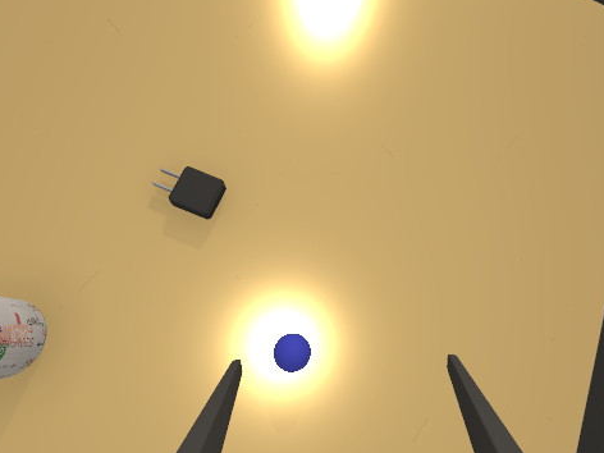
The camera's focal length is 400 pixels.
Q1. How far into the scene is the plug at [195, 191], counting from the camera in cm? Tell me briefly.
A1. 32.1 centimetres or so.

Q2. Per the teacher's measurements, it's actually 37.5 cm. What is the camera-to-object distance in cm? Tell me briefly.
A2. The depth is 37.5 centimetres.

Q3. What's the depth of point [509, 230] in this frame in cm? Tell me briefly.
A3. That's 39.9 centimetres.

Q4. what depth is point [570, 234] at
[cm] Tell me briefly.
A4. Depth: 40.1 centimetres.

